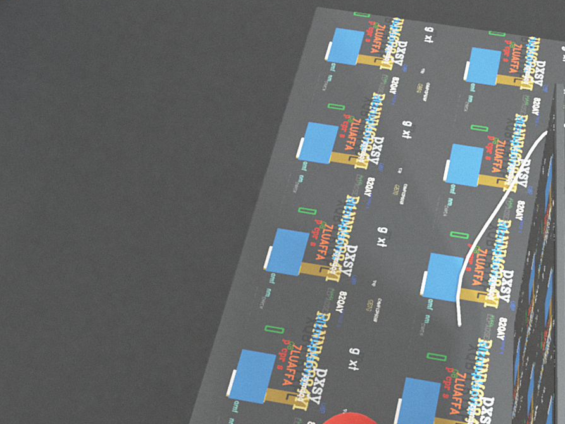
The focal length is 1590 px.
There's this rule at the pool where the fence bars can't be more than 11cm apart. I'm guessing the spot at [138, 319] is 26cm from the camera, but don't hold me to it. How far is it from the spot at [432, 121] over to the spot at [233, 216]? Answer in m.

0.83 m

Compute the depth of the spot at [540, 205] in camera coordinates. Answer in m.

1.5 m

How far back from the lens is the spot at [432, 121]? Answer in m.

2.05 m

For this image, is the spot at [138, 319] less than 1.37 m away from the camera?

no

